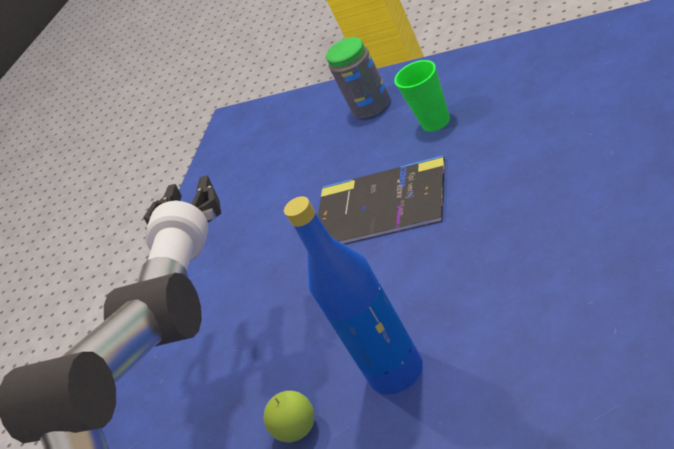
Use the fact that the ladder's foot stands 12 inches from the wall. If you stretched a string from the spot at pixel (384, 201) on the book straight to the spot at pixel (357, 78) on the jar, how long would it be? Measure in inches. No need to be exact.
10

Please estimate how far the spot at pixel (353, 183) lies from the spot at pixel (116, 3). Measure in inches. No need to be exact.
159

